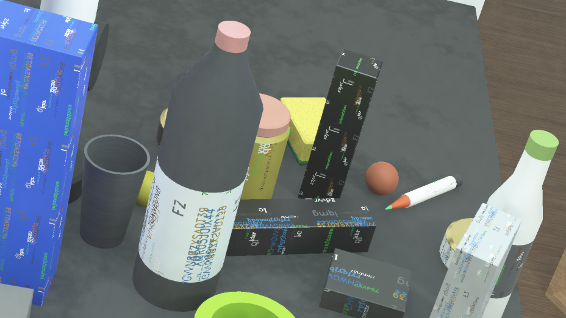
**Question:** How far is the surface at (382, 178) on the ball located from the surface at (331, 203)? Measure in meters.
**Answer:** 0.1

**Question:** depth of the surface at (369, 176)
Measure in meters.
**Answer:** 1.61

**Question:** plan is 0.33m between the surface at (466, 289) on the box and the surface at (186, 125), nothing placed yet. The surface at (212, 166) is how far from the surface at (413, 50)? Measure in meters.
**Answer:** 0.72

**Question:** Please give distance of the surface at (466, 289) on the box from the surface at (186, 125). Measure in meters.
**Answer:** 0.32

